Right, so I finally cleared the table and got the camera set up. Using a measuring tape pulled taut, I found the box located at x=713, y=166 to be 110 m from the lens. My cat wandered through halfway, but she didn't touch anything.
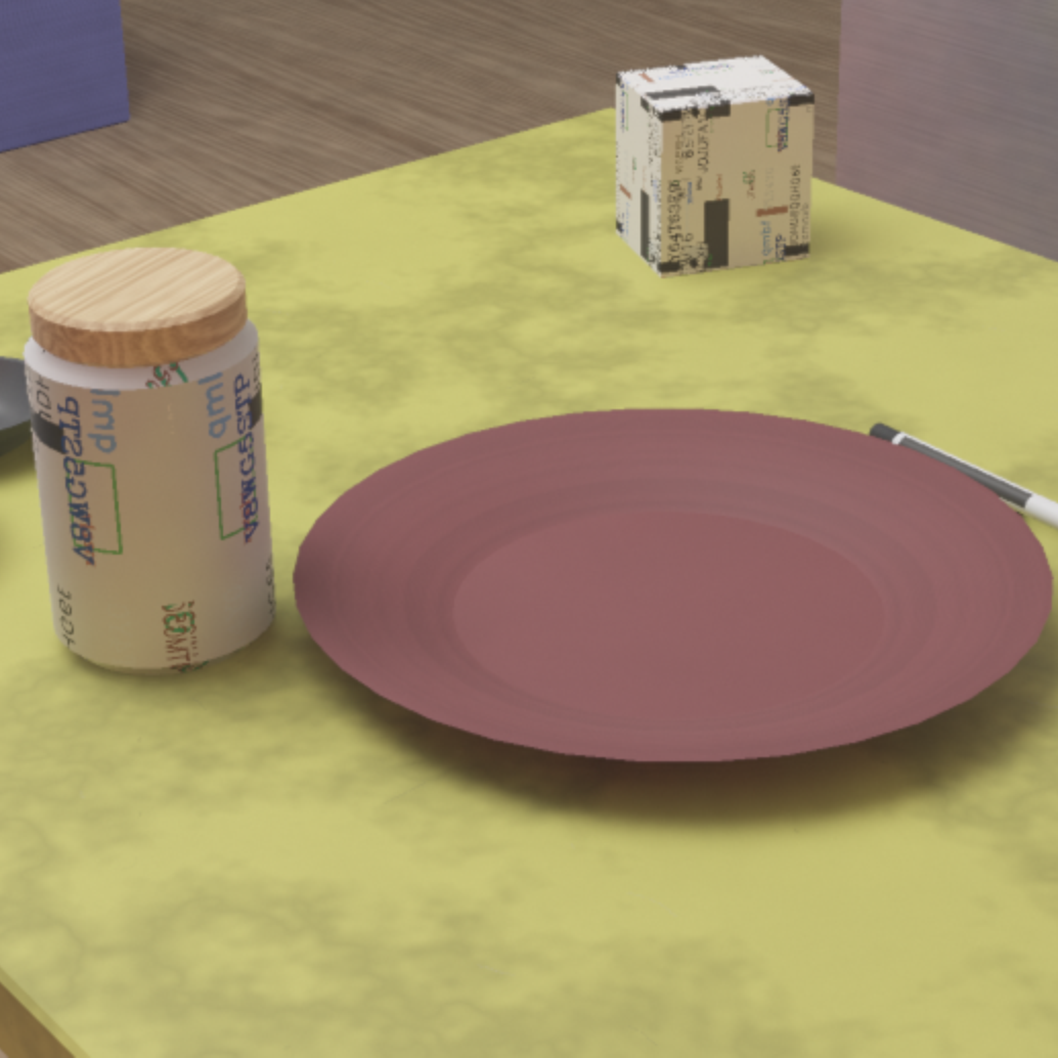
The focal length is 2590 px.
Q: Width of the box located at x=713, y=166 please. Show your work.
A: 110 m can't be right, so I'll go by the picture.
Distance ≈ 114.2 cm
Edges: (616, 166), (811, 166)
Size in the image = 811 − 616 = 195 px
Real size = distance × size in the image / focal length = 114.2 × 195 / 2590 = 8.6 cm
